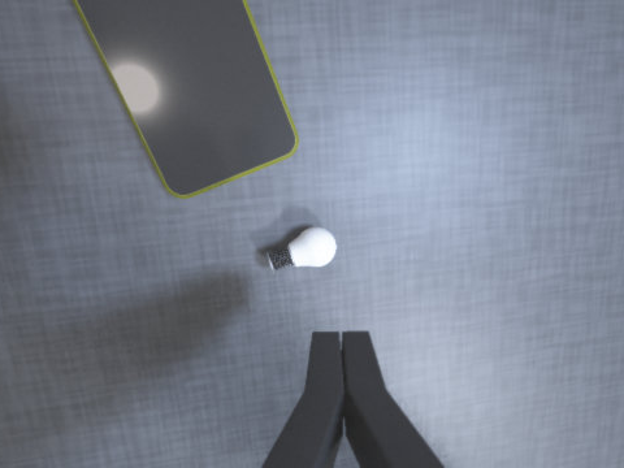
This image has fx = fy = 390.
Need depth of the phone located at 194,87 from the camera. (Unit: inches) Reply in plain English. The phone located at 194,87 sits about 7.1 inches away.
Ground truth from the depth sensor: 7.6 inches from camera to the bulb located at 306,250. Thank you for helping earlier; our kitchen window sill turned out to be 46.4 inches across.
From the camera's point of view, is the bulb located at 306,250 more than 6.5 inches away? Yes.
